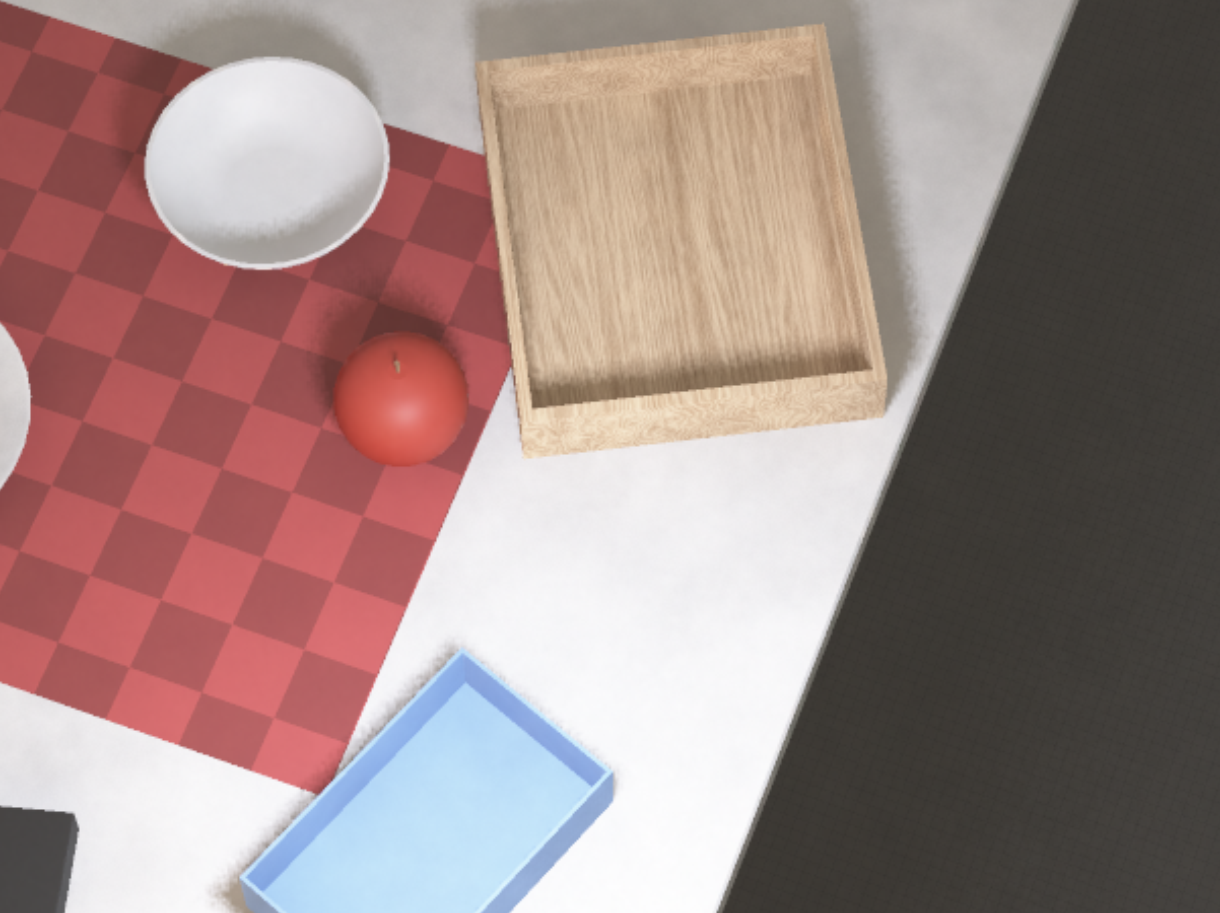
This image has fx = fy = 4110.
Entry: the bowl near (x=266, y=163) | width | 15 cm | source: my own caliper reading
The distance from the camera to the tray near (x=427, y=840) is 234 cm.
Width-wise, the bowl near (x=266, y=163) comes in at 15 cm.
